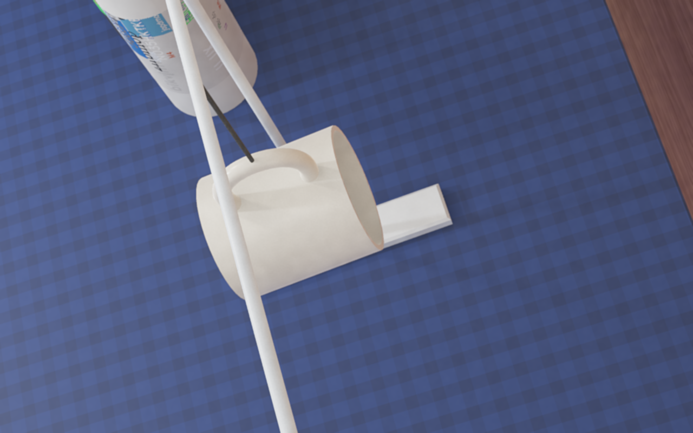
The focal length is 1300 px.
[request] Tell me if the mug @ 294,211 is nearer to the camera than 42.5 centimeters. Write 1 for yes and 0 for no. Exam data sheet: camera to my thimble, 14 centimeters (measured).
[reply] 0.
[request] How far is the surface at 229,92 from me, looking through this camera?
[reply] Somewhere near 98.6 centimeters.
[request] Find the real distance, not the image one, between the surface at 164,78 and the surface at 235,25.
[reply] About 6.7 centimeters, straight-line.
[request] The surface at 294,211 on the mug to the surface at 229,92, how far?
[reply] Close to 33 centimeters.
